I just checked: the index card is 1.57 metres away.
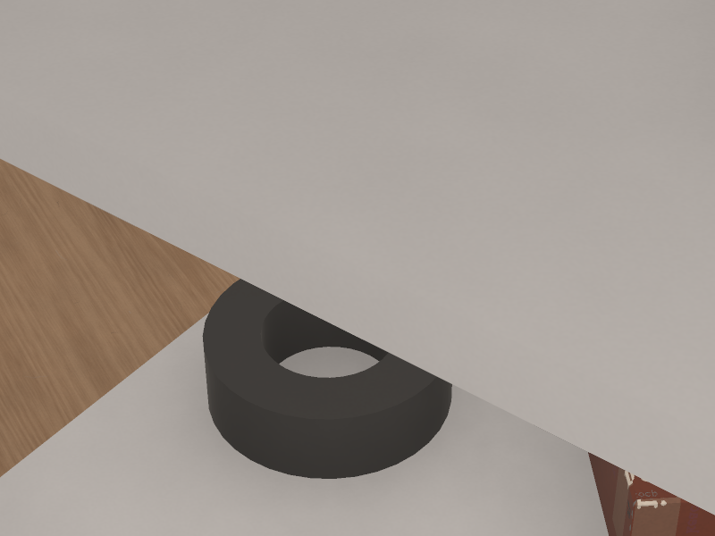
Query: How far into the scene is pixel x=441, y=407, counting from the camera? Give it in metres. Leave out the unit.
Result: 0.401
